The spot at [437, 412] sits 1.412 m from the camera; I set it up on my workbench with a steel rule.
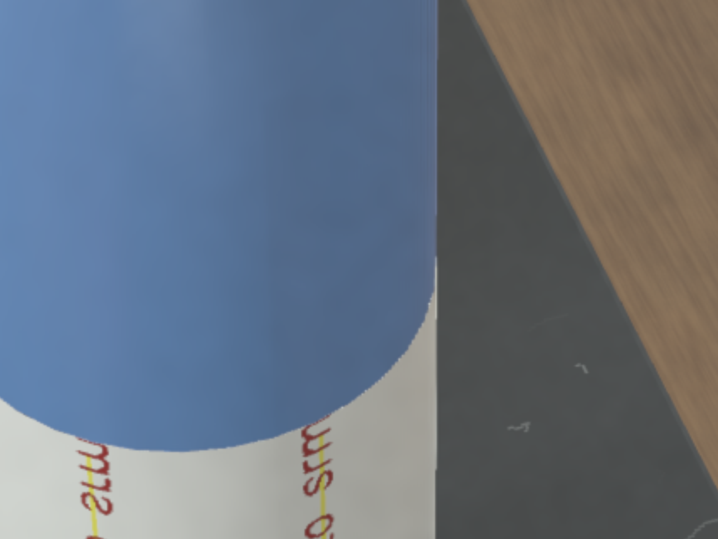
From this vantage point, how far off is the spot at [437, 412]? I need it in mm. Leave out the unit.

1412

